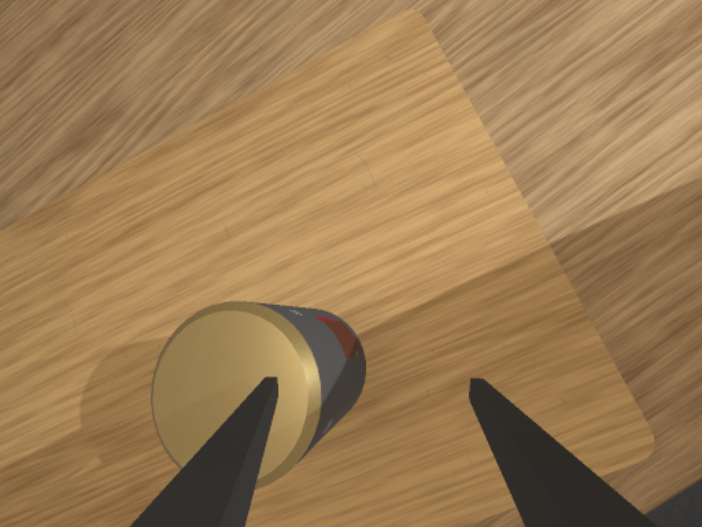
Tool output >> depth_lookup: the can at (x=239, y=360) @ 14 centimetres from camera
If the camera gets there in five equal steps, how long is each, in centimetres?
2.8
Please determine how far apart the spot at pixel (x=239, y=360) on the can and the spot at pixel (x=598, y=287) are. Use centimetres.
17.7
